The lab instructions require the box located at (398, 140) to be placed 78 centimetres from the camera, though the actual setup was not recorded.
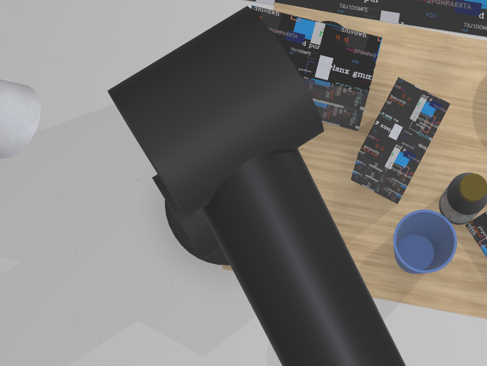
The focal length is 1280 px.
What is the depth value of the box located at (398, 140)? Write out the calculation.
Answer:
Actual span ≈ 6.3 cm
Edges: (372, 127), (424, 154)
Span in the image = sqrt((424 - 372)^2 + (154 - 127)^2) = 59 px
Distance from the camera = focal length * actual span / span in the image = 1280 * 6.3 / 59 = 136.7 cm
